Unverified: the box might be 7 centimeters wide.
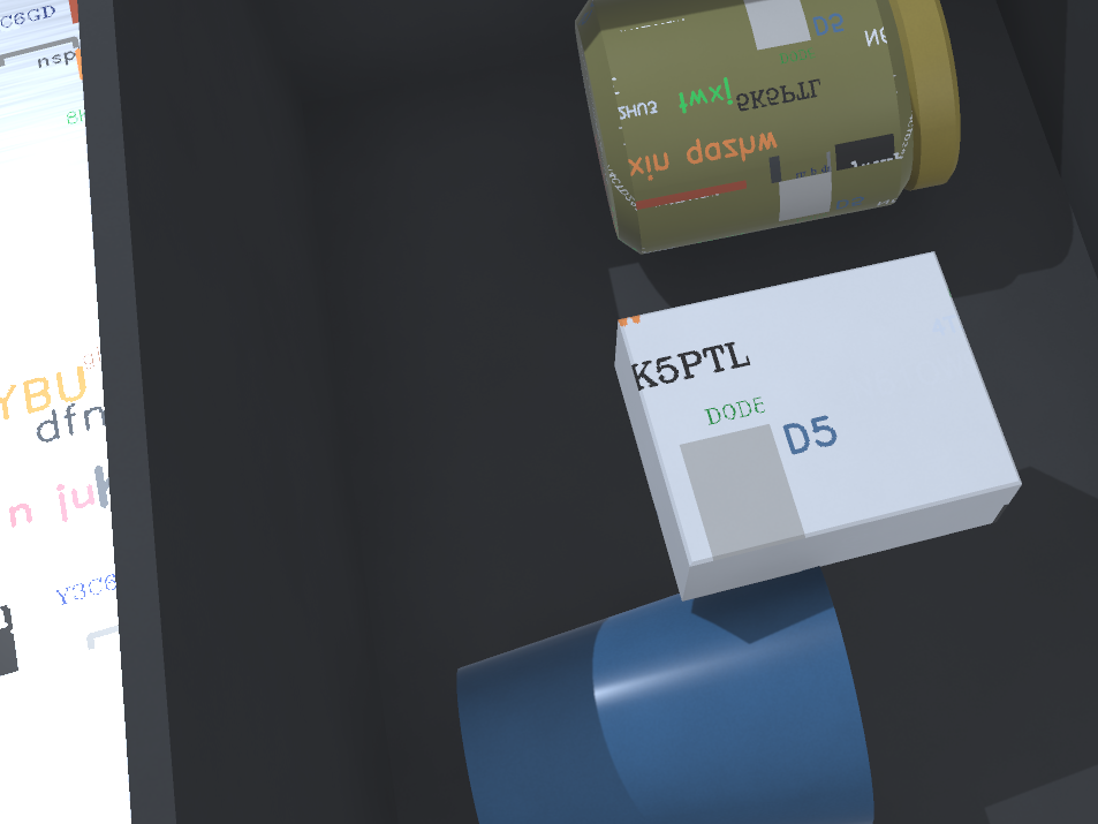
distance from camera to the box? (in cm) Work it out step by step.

Actual span ≈ 9.0 cm
Endpoints: (643, 462), (981, 377)
Apparent span = √((981 - 643)² + (462 - 377)²) = 349 px
Focal length ≈ 1720 px
Distance = focal length · actual span / apparent span = 1720 · 9.0 / 349 = 44.4 cm
